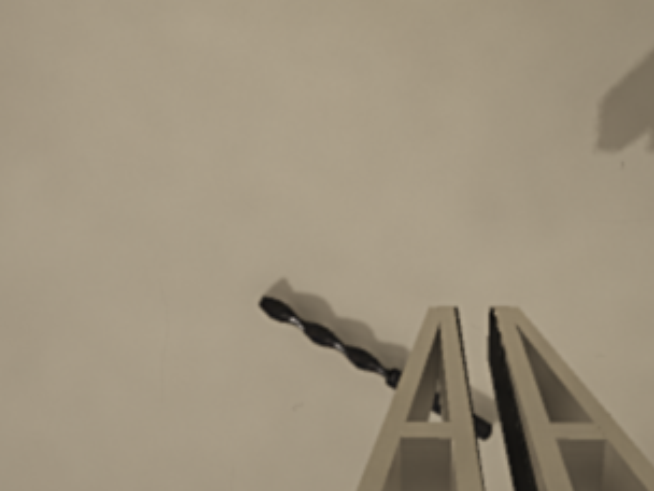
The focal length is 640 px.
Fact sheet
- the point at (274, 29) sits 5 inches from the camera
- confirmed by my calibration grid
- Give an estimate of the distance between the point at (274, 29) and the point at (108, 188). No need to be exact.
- 2 inches.
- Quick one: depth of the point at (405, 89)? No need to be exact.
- 5 inches.
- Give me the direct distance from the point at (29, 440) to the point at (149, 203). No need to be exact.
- 3 inches.
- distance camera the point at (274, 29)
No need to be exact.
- 5 inches.
